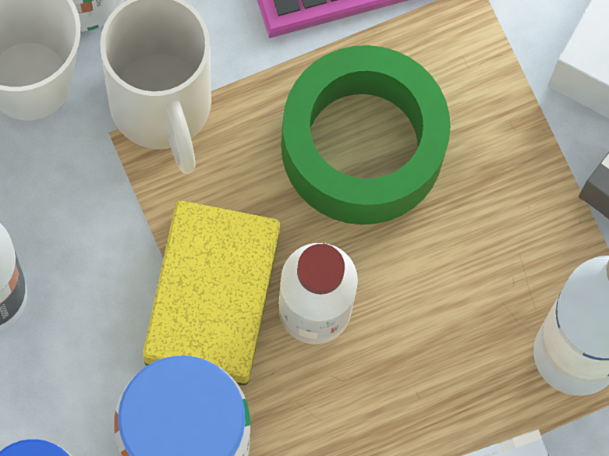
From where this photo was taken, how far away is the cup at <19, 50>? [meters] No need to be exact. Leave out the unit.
1.6

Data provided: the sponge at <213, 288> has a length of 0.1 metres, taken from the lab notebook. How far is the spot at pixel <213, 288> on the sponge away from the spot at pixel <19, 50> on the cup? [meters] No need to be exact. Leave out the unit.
0.2

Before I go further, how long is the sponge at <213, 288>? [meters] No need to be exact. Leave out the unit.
0.1

